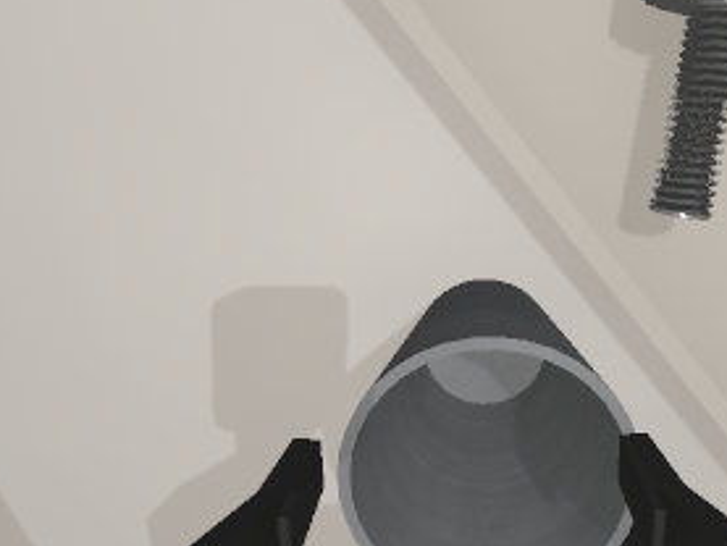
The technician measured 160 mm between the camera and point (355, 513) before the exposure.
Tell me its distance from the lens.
160 mm
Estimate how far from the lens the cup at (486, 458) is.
212 mm
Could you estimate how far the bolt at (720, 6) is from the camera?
166 mm
